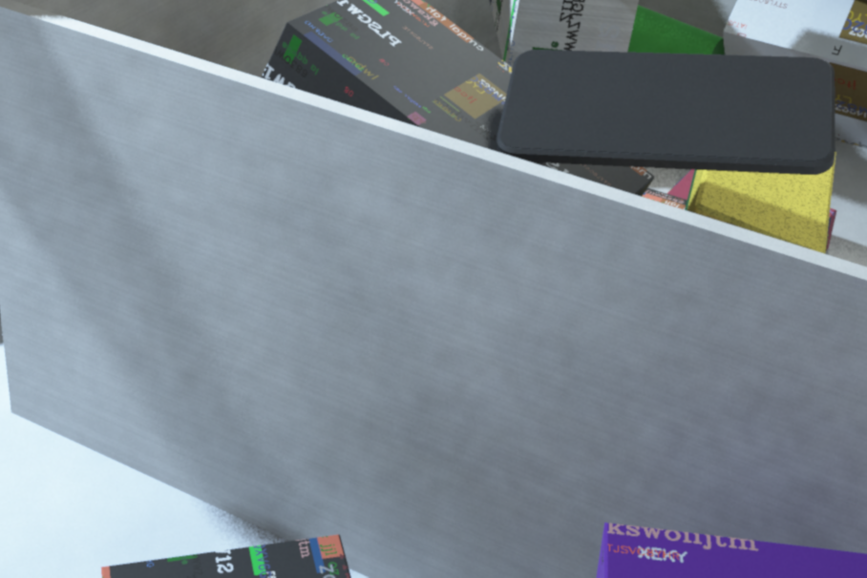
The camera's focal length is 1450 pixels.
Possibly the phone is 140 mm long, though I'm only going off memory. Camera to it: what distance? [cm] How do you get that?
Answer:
Physical size ≈ 14.6 cm
Edges: (505, 102), (834, 117)
Size in pixels = √((834 - 505)² + (117 - 102)²) = 329 px
Distance = focal length × physical size / size in pixels = 1450 × 14.6 / 329 = 64.3 cm
